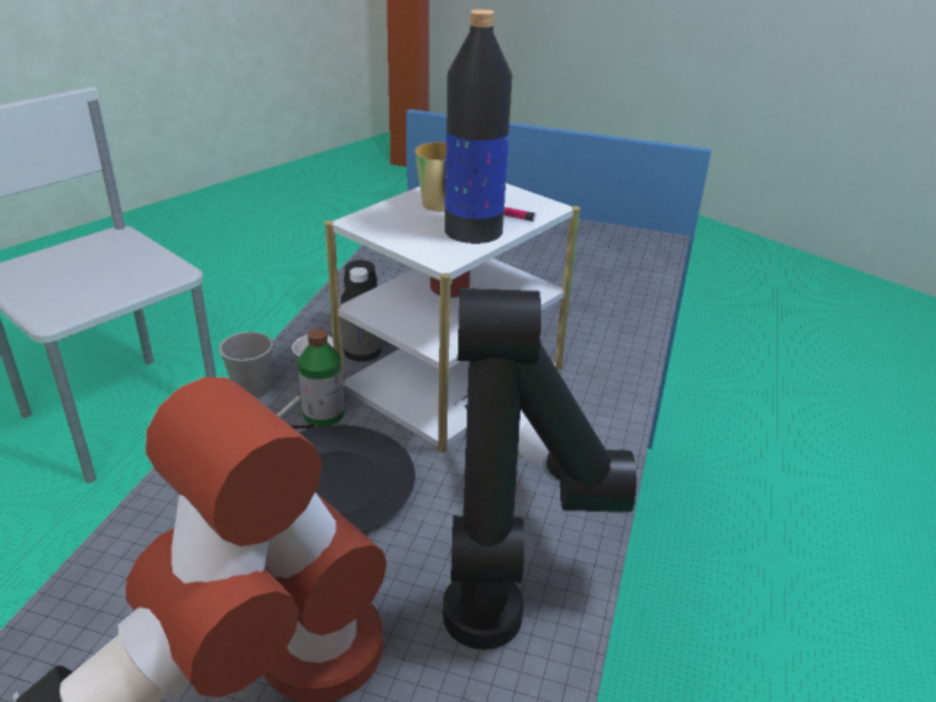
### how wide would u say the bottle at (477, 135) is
84 mm

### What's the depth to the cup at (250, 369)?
1356 mm

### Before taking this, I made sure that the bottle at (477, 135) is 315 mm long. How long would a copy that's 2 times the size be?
630 mm

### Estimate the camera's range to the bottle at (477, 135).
1127 mm

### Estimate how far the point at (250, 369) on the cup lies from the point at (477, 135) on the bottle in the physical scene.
537 mm

